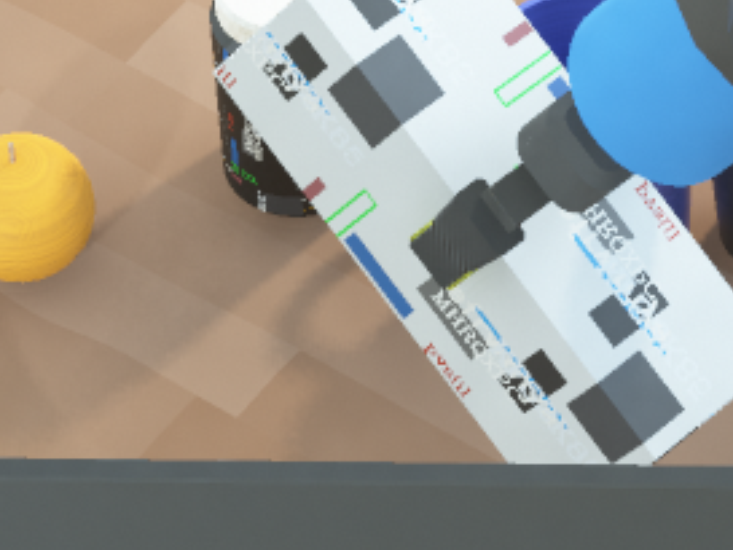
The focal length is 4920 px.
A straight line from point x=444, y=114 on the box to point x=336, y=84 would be 4 cm long.
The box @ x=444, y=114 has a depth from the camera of 175 cm.
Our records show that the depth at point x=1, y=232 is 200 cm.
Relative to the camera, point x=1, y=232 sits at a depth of 200 cm.
